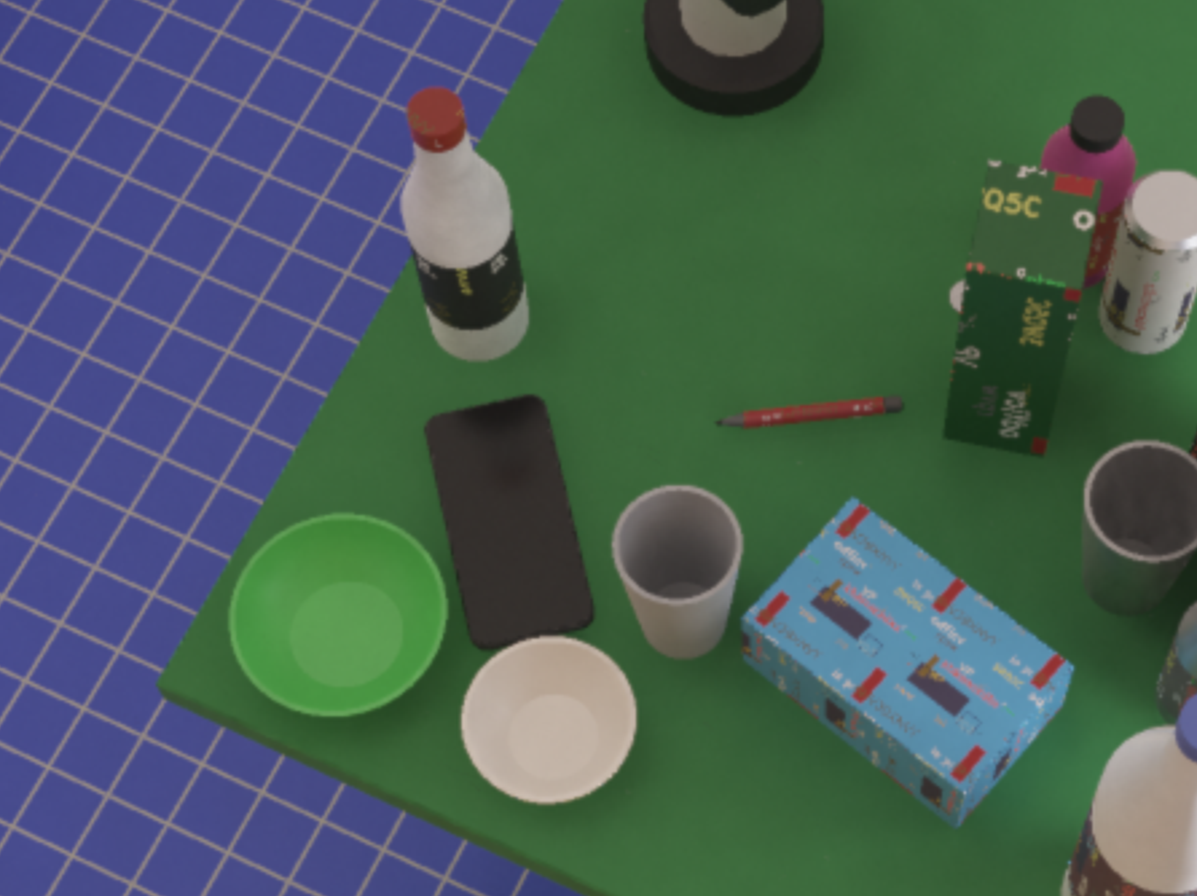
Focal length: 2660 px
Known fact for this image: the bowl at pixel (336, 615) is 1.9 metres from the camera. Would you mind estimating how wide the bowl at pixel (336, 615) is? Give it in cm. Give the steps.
Distance ≈ 190.0 cm (as stated)
Endpoints: (232, 615), (444, 615)
Size in pixels = 444 - 232 = 212 px
Actual size = distance × size in pixels / focal length = 190.0 × 212 / 2660 = 15.1 cm
